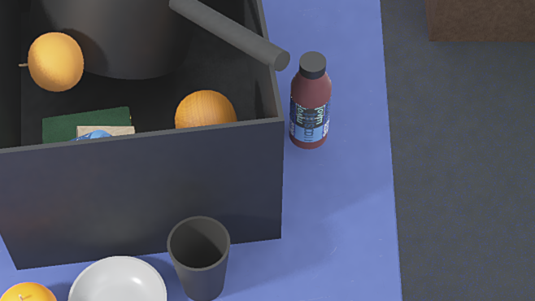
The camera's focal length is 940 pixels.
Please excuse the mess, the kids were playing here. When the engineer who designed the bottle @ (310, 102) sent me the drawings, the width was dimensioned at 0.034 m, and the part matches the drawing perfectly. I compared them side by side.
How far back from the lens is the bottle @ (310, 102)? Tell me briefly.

Depth: 0.793 m.

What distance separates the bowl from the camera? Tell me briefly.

It's 0.77 m away.

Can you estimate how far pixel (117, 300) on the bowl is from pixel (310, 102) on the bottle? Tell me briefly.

It comes to 0.232 m.

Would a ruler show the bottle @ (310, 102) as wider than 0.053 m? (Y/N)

N

